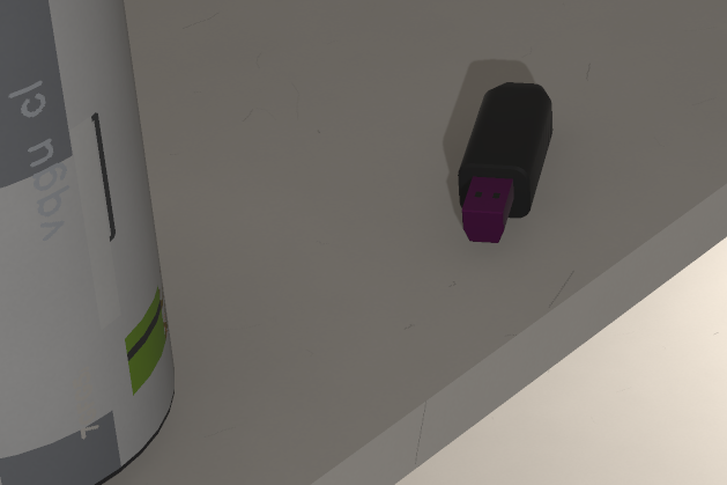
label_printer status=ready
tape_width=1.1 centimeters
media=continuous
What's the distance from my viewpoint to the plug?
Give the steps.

Actual size ≈ 1.5 cm
Edge pixels: (465, 151), (539, 173)
Apparent size = √((539 - 465)² + (173 - 151)²) = 77 px
Focal length ≈ 2490 px
Depth = focal length · actual size / apparent size = 2490 · 1.5 / 77 = 48.5 cm
